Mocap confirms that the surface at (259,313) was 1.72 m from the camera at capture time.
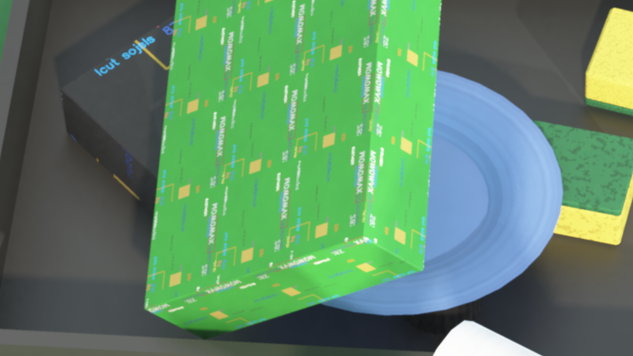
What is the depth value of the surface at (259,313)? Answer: 1.72 m
